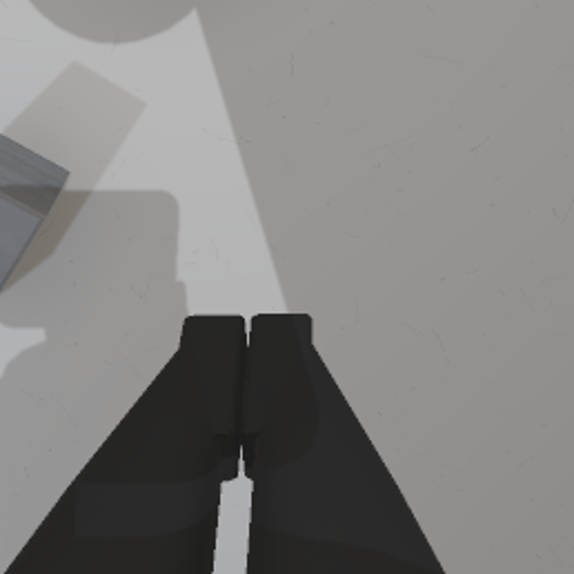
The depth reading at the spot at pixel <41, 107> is 28 cm.
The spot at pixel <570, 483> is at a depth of 38 cm.
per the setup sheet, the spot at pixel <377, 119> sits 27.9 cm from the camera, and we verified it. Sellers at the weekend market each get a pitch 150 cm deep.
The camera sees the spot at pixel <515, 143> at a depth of 28.3 cm.
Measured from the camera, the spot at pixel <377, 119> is 27.9 cm away.
